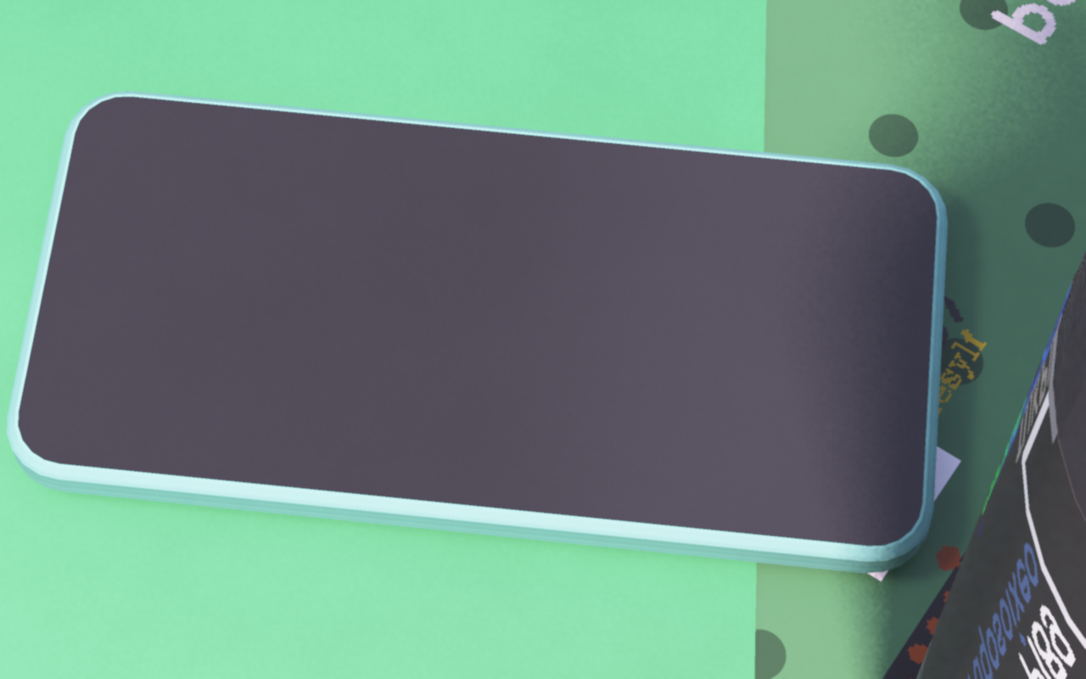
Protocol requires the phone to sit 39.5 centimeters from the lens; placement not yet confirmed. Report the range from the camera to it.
46 centimeters

